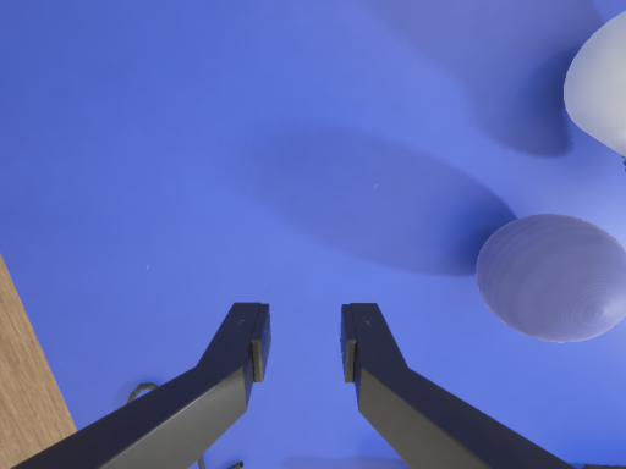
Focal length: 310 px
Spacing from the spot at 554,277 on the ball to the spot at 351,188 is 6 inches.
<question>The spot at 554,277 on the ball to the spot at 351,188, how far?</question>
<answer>6 inches</answer>
